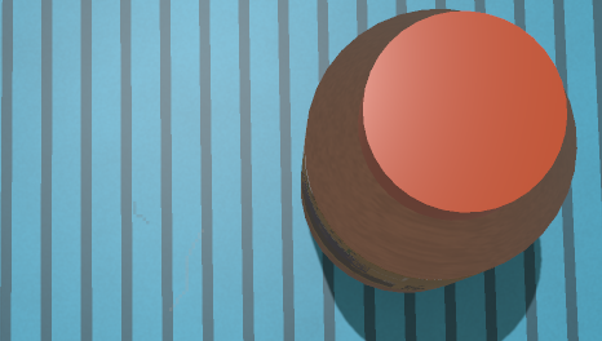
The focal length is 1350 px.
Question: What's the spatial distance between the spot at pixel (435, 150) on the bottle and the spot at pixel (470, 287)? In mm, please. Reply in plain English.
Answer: Looks like 101 mm.

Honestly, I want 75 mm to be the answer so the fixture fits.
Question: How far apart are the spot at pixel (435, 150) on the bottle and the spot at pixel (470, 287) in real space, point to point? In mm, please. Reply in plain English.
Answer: Somewhere around 101 mm.

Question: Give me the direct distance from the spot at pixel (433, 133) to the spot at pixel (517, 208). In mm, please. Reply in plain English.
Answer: roughly 25 mm

